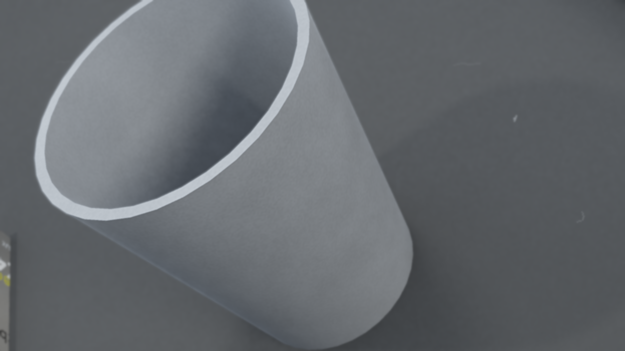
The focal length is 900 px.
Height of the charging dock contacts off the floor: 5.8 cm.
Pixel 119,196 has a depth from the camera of 24.9 cm.
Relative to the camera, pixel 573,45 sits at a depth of 29.3 cm.
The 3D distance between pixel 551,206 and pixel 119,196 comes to 12.3 cm.
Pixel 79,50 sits 43.7 cm from the camera.
